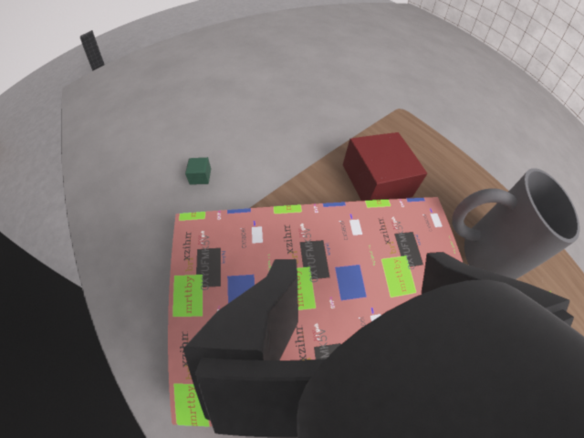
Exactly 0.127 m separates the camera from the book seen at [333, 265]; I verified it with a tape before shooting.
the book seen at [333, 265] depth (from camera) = 0.127 m.
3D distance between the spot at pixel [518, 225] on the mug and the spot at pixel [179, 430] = 0.201 m.
